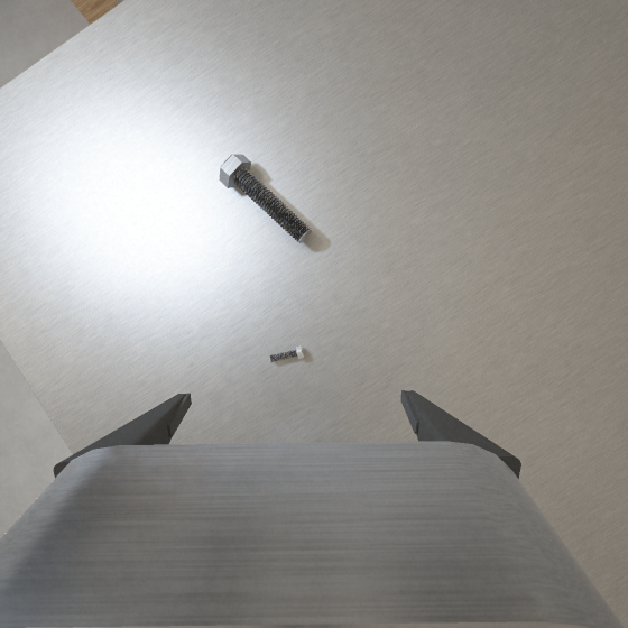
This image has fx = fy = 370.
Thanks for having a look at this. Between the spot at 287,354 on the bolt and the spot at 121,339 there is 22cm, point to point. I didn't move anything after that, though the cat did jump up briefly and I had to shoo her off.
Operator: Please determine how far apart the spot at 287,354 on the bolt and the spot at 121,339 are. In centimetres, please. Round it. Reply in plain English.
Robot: A straight line from the spot at 287,354 on the bolt to the spot at 121,339 would be 22cm long.
